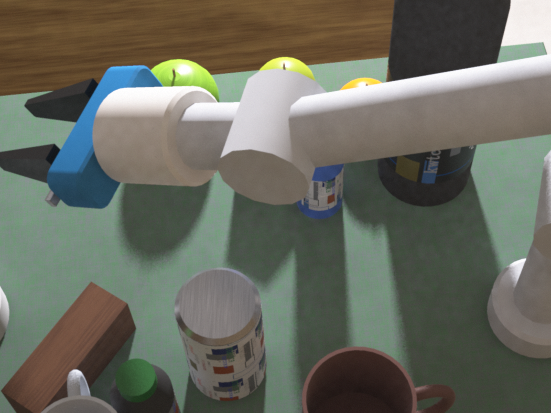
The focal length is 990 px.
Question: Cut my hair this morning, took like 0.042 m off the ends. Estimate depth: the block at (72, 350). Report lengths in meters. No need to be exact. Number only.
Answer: 0.81

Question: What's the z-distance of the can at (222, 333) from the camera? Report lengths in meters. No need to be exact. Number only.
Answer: 0.74

